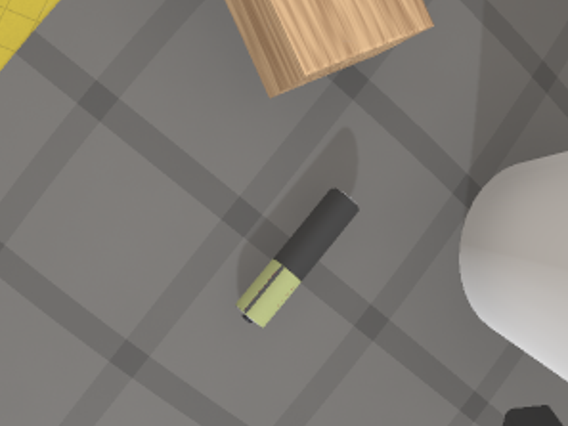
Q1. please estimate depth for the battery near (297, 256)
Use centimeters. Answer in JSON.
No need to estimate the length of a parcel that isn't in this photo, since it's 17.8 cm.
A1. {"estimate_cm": 16.4}

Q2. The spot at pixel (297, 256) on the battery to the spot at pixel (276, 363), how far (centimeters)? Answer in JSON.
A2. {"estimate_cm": 3.6}

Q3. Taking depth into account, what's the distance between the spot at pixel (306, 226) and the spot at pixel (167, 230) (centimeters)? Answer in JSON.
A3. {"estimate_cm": 3.9}

